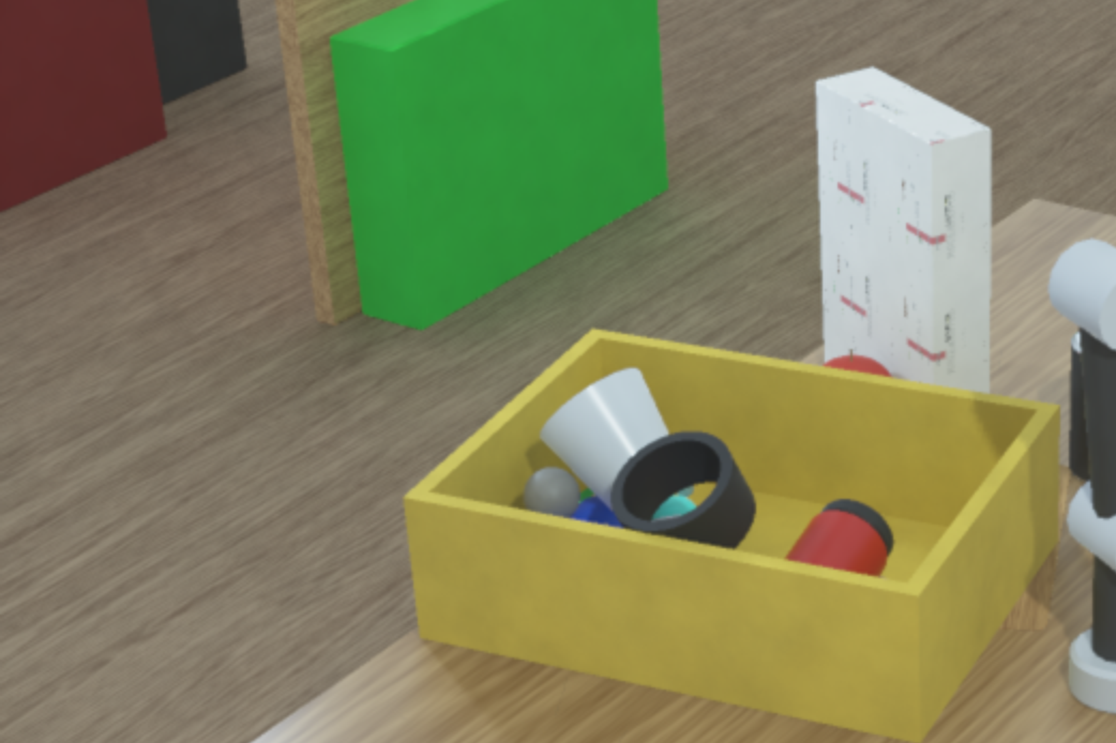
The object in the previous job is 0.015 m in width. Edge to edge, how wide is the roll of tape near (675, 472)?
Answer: Roughly 0.1 m
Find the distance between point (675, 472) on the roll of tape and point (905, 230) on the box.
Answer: Roughly 0.34 m
